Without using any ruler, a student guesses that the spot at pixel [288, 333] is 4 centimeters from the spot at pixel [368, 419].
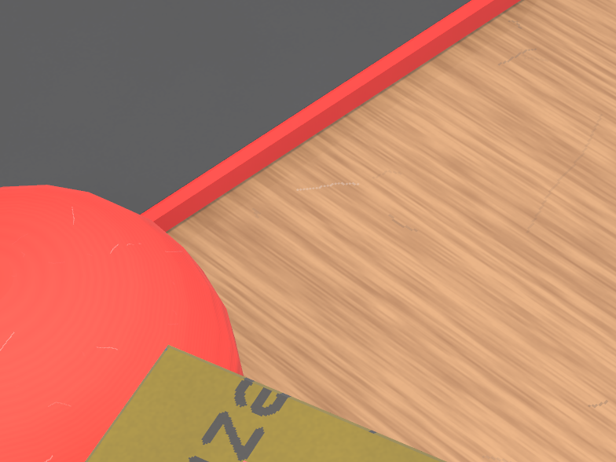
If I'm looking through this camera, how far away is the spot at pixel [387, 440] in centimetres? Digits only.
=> 30.1
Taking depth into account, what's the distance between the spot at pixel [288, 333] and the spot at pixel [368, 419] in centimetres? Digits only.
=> 2.6
